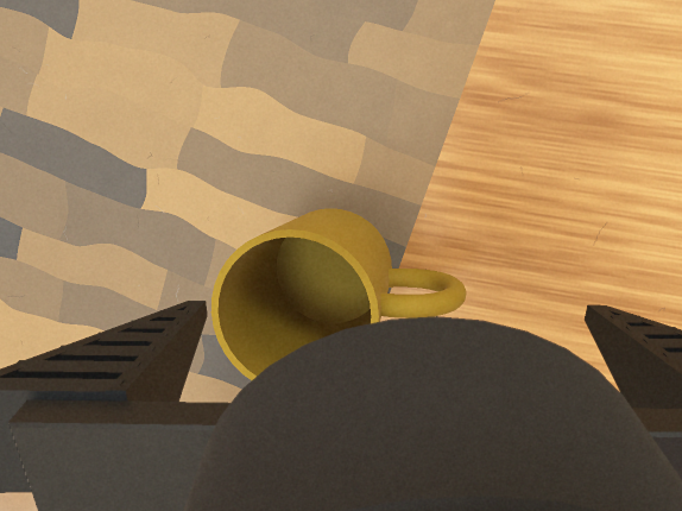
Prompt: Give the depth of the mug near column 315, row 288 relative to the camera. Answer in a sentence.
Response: The range from the camera to the mug near column 315, row 288 is 30.3 cm.

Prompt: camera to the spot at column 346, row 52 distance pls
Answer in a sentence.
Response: The camera sees the spot at column 346, row 52 at a depth of 28.1 cm.

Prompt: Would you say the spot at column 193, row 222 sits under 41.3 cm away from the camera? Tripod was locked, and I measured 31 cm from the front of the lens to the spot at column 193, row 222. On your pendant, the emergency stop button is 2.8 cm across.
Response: Yes

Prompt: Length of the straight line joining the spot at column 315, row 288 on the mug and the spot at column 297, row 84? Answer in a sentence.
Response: Measured in 3D, the distance from the spot at column 315, row 288 on the mug to the spot at column 297, row 84 is 11.2 cm.

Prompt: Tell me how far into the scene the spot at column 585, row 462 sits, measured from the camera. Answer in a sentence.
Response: Seen from the camera, the spot at column 585, row 462 lies at a depth of 4.4 cm.

